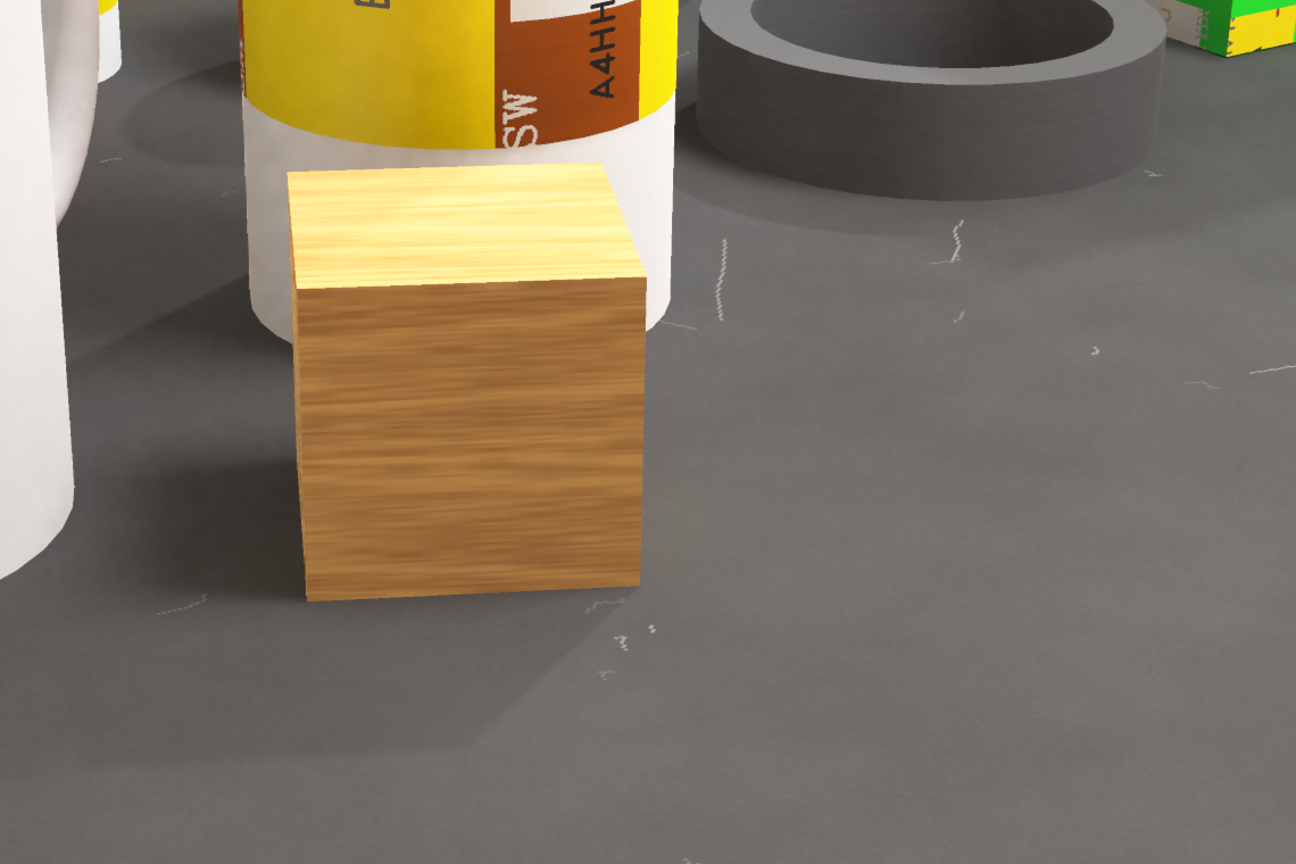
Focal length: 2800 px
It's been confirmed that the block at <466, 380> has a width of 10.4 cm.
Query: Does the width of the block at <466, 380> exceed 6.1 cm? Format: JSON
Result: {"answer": true}
